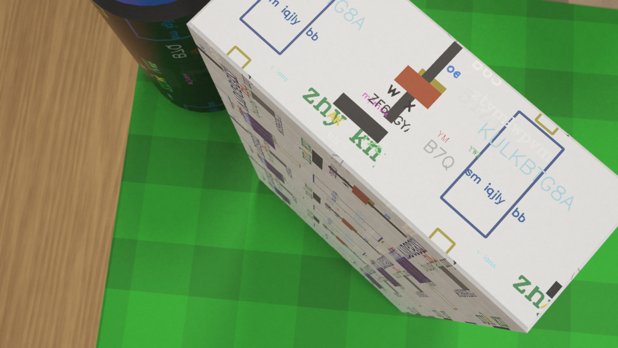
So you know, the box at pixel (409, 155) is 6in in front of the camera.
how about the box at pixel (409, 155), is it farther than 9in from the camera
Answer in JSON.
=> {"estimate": false}
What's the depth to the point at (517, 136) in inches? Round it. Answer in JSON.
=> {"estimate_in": 6}
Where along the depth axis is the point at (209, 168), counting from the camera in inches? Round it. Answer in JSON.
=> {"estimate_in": 15}
